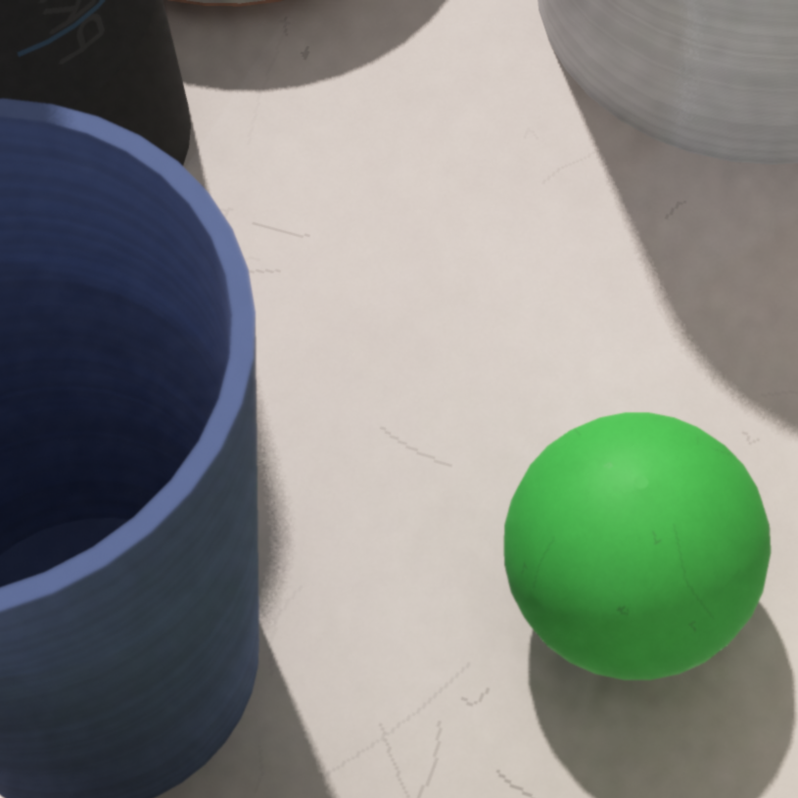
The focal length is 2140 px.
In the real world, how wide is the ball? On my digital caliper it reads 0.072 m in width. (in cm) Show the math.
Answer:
Actual span ≈ 7.2 cm, as given
Answer: 7.2 cm
